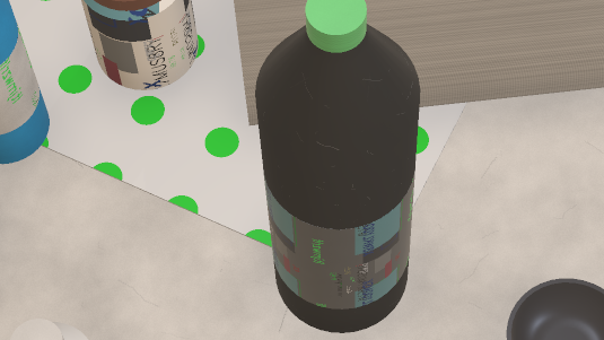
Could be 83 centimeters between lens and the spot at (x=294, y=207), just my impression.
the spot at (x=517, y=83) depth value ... 106.9 centimeters
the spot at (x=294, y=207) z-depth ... 86.4 centimeters
